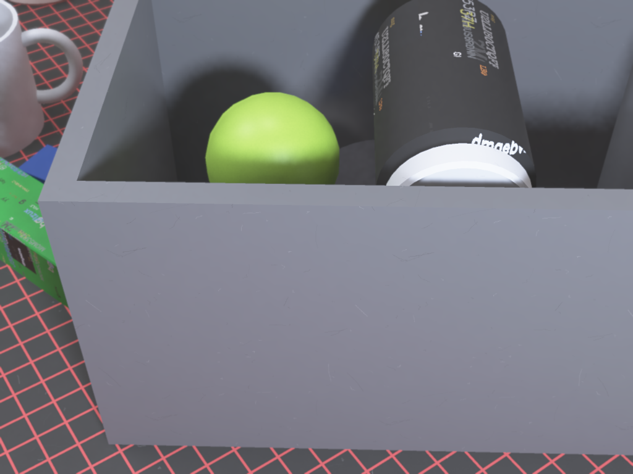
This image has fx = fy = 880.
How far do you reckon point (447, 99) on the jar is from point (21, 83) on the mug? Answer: Roughly 35.8 cm.
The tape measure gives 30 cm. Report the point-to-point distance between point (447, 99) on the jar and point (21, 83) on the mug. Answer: 30 cm.
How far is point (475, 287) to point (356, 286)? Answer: Roughly 4.2 cm.
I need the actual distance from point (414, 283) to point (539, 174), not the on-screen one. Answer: Roughly 19.4 cm.
